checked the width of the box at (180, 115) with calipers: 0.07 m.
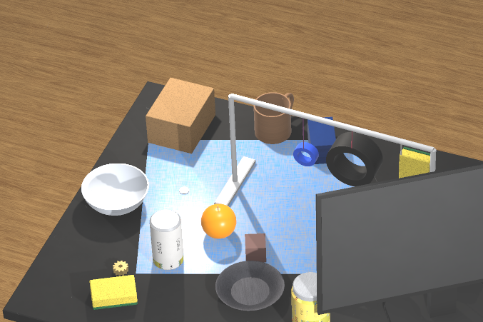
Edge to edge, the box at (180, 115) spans 0.07 m.
